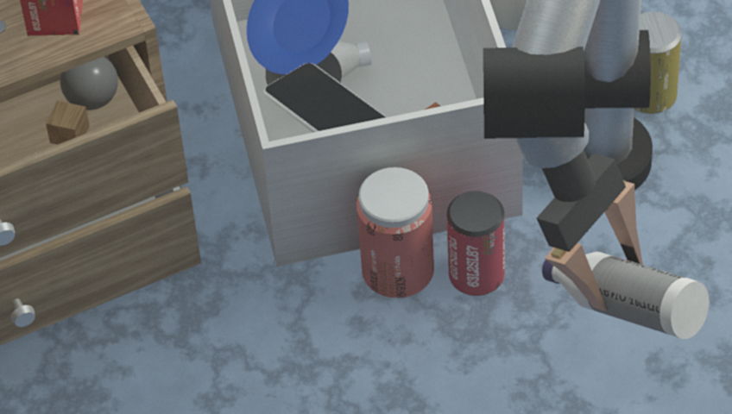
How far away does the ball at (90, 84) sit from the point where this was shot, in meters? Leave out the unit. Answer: 3.1
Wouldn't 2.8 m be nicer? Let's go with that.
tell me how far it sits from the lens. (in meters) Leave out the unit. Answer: 3.1
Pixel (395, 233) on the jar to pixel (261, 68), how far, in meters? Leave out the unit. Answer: 0.4
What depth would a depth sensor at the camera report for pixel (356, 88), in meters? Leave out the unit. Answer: 3.4
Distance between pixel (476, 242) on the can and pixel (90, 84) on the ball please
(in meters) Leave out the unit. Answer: 0.5
